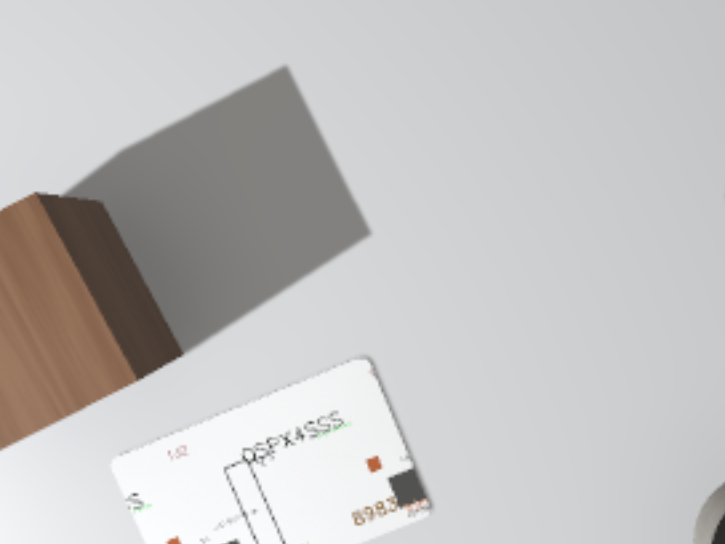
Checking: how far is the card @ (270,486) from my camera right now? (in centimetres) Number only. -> 27.7
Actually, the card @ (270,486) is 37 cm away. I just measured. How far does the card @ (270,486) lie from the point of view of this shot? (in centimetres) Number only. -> 37
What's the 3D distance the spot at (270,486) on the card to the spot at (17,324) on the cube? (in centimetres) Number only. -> 12.4
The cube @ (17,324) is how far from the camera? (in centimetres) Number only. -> 30.2
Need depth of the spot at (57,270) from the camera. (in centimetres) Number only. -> 30.1
